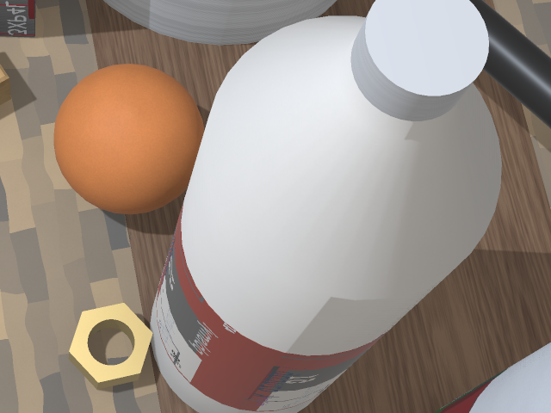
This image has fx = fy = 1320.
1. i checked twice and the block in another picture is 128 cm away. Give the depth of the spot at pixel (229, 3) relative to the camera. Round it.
Its depth is about 60 cm.
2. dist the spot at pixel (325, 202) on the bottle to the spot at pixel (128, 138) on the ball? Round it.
I'd say 22 cm.
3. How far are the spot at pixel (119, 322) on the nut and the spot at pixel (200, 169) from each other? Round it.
Approximately 20 cm.
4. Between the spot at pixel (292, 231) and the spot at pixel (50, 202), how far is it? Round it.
The distance is about 27 cm.
